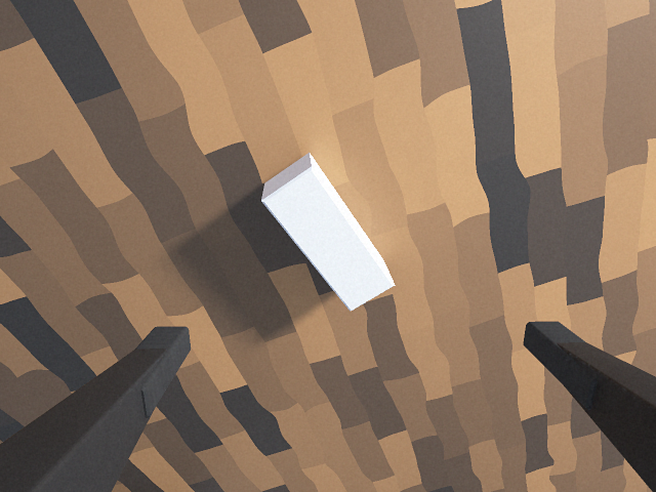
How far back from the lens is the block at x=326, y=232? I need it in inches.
Approximately 7.5in.
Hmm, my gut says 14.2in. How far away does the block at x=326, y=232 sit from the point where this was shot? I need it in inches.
Approximately 7.5in.
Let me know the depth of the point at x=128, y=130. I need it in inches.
Approximately 7.4in.
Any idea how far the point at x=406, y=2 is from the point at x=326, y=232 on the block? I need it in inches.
Approximately 4.4in.
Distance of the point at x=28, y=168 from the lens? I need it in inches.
Approximately 7.6in.
